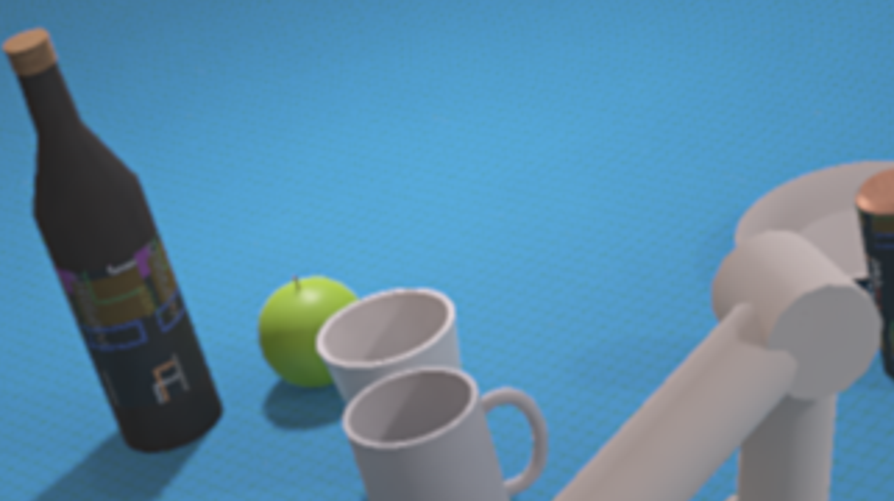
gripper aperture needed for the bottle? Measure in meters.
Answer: 0.07 meters
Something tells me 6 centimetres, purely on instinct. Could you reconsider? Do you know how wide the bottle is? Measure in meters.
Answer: 0.07 meters
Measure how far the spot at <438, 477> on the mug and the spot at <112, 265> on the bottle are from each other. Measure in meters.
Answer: 0.32 meters
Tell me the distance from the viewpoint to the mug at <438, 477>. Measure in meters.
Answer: 1.35 meters
